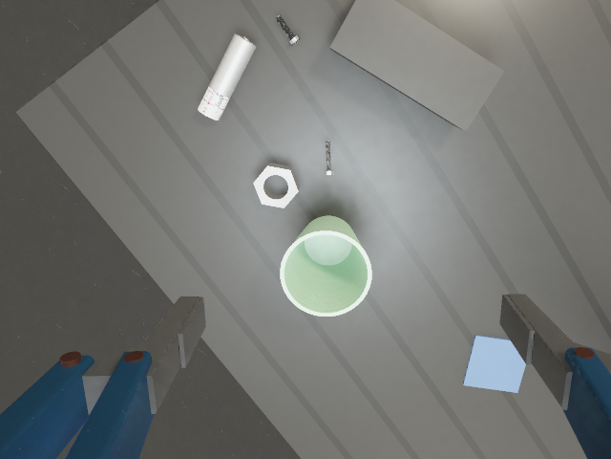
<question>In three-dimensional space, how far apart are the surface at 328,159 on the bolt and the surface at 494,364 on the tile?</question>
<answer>244 mm.</answer>
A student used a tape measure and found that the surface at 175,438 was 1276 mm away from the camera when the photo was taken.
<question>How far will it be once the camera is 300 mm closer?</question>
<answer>976 mm.</answer>
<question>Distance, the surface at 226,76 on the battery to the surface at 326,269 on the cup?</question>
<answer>175 mm.</answer>
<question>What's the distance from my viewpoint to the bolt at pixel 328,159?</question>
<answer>433 mm.</answer>
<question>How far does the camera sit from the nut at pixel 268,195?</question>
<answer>436 mm.</answer>
